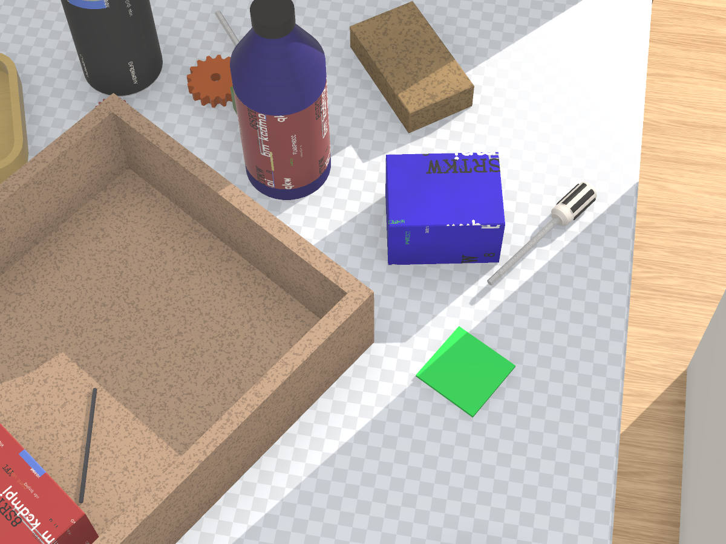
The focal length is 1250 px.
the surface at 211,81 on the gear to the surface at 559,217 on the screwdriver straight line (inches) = 12.1
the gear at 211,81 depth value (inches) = 40.3
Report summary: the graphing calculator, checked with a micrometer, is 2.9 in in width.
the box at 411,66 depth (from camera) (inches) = 39.6
